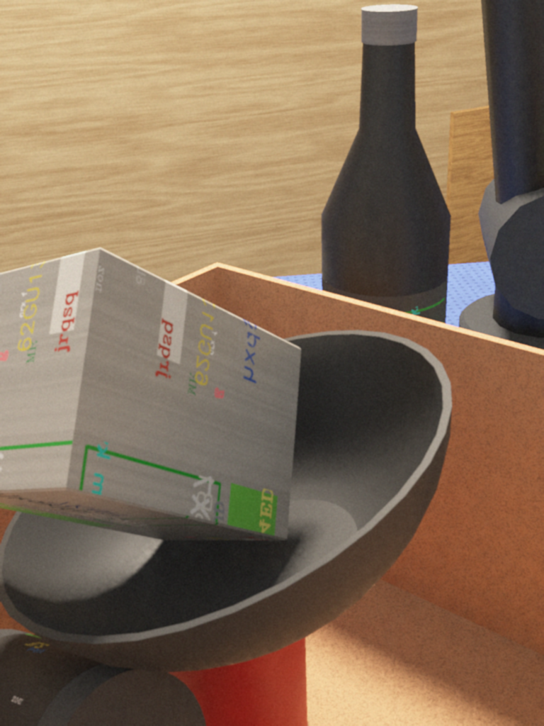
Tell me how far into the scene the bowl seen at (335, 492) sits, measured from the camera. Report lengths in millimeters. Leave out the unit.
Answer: 391
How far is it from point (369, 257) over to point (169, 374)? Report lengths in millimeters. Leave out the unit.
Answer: 241
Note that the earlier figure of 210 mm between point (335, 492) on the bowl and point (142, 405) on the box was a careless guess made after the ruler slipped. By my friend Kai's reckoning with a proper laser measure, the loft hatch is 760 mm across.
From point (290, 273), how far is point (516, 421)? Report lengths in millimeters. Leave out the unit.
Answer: 2589
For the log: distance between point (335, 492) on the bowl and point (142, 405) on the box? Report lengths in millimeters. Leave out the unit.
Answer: 113
